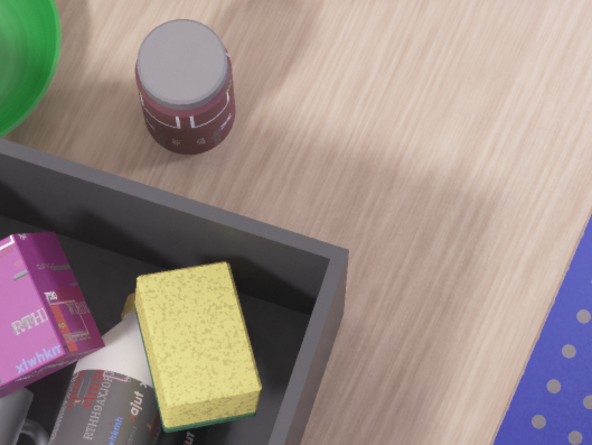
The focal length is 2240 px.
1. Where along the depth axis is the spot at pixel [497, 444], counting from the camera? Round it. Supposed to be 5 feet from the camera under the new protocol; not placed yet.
7 feet
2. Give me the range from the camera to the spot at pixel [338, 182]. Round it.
5 feet
